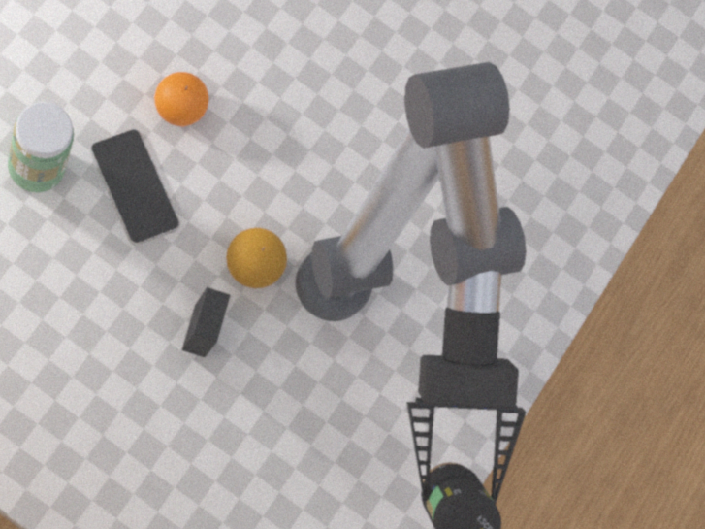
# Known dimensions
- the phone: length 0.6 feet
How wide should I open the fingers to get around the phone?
0.3 feet
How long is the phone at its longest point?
0.6 feet.
